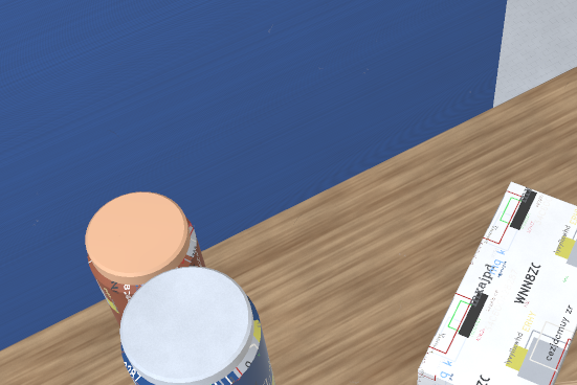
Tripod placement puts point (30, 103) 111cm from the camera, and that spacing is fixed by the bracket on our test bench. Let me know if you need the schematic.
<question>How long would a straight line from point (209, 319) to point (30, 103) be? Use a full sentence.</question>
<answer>The direct distance between point (209, 319) and point (30, 103) works out to 40cm.</answer>
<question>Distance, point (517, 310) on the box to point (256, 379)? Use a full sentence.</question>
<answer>Between point (517, 310) on the box and point (256, 379), the distance is 27cm.</answer>
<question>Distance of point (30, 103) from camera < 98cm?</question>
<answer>No.</answer>
